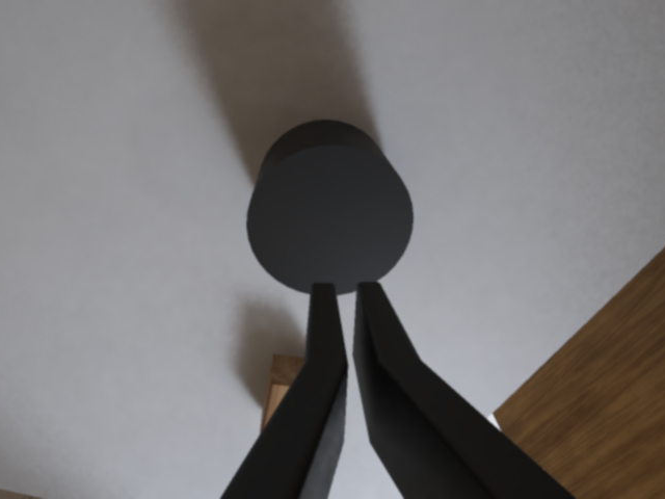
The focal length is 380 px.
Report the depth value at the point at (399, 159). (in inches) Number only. 6.9
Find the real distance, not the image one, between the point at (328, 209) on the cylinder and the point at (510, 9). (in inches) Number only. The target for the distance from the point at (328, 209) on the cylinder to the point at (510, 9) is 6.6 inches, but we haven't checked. 4.1
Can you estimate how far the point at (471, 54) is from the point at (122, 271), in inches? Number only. 7.6
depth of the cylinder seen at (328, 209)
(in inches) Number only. 5.4
